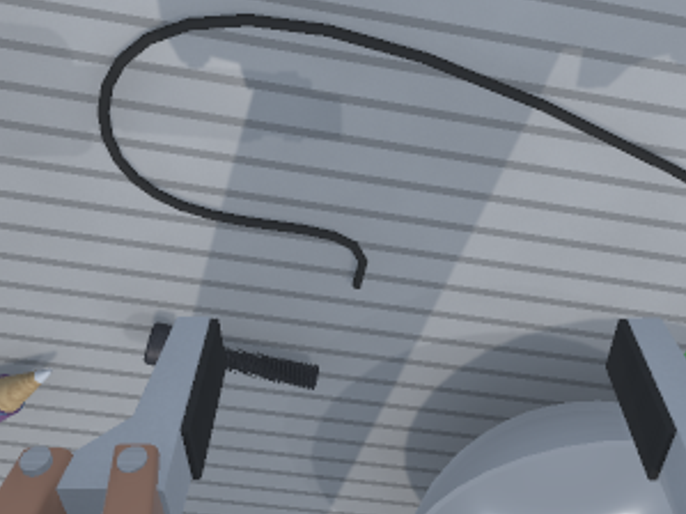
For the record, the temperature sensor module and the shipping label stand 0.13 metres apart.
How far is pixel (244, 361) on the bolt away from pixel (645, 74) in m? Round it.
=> 0.17 metres
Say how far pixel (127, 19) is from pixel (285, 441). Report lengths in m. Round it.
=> 0.19 metres
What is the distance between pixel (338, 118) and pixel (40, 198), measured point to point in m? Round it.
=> 0.1 metres
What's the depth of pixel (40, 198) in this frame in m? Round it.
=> 0.22 metres
